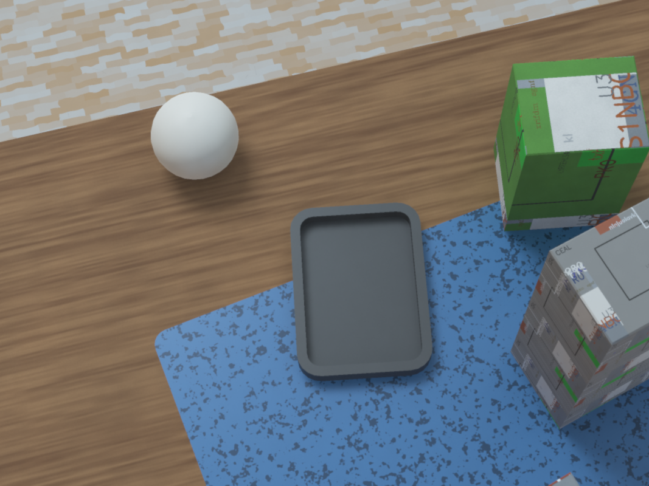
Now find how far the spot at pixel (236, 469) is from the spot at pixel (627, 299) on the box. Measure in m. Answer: ~0.273 m
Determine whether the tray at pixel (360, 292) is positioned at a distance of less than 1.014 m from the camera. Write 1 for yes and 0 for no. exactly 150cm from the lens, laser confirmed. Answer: 0
